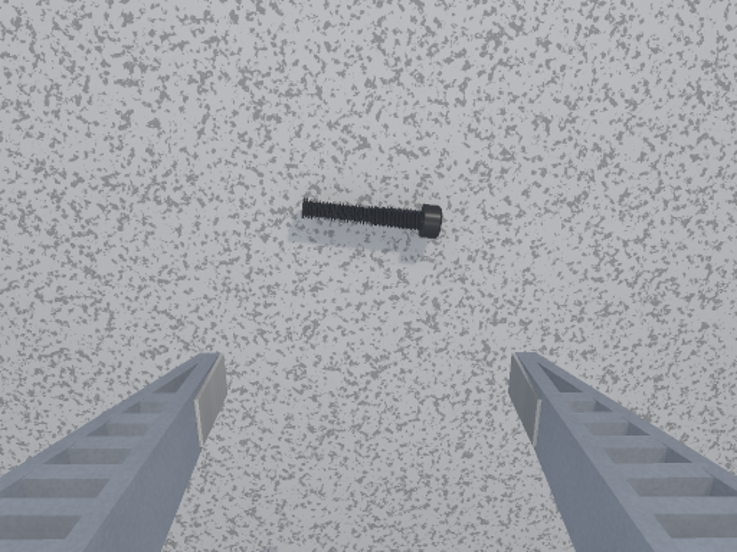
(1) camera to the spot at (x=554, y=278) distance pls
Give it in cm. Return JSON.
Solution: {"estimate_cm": 27.1}
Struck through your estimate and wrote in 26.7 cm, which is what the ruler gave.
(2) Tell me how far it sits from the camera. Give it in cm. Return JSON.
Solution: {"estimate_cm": 26.7}
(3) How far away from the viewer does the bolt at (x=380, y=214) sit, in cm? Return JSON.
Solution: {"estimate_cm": 24.3}
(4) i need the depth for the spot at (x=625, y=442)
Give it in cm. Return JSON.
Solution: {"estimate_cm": 9.4}
